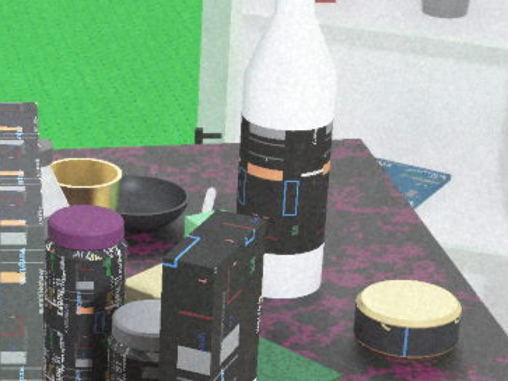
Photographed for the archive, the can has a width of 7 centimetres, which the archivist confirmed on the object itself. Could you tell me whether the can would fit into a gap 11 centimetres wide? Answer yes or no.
yes
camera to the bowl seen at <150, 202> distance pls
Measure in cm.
159
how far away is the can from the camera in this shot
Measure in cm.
136
